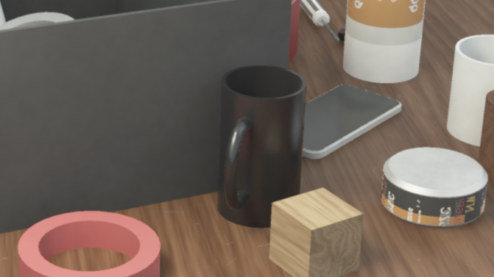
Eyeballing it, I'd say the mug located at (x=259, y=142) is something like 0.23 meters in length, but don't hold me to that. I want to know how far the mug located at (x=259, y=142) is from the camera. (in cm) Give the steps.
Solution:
Real size: about 13.1 cm
Edges: (258, 227), (264, 65)
Apparent size = sqrt((264 - 258)^2 + (227 - 65)^2) = 162 px
Focal length: about 1450 px
Depth = focal length * real size / apparent size = 1450 * 13.1 / 162 = 117.3 cm
